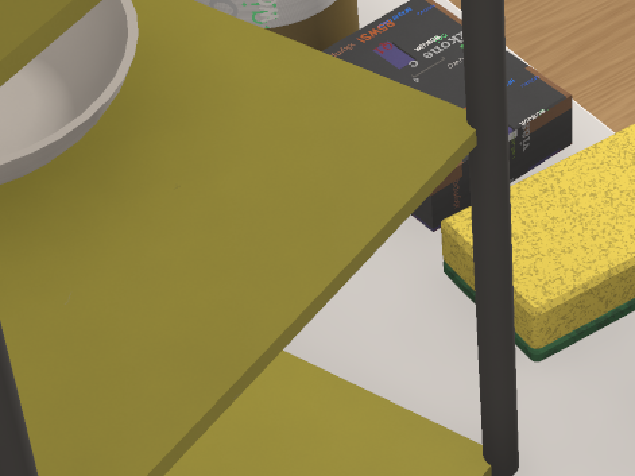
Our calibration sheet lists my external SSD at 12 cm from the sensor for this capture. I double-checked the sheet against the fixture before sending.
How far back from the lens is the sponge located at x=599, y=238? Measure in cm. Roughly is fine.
around 86 cm
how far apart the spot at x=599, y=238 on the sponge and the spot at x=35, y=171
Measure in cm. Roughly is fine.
around 24 cm
